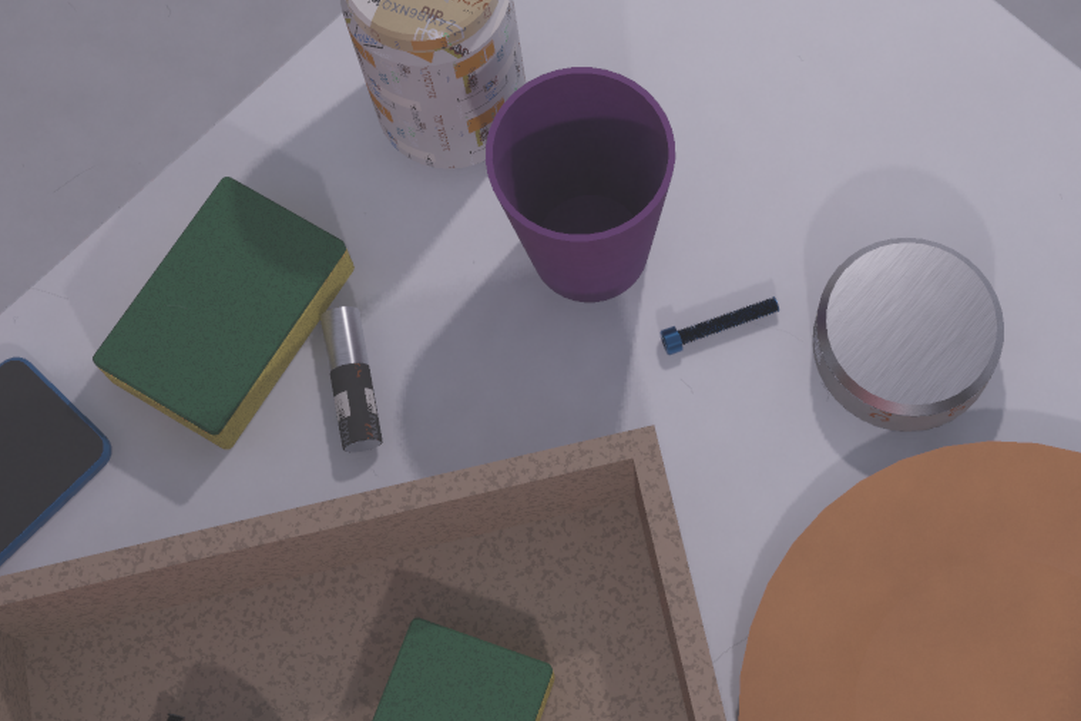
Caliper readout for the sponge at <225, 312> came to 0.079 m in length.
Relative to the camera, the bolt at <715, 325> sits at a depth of 0.653 m.
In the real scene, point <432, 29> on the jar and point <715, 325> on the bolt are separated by 0.144 m, point to point.
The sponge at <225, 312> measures 0.054 m across.
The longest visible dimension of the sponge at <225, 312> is 0.079 m.
